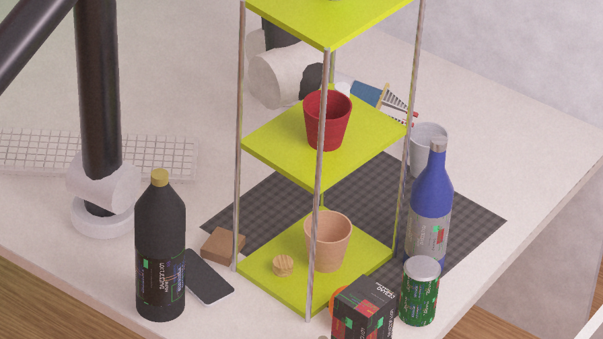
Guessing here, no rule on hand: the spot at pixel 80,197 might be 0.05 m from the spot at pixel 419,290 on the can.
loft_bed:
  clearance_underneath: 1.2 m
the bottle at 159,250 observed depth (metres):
3.03
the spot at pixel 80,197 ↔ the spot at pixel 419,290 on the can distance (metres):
0.66
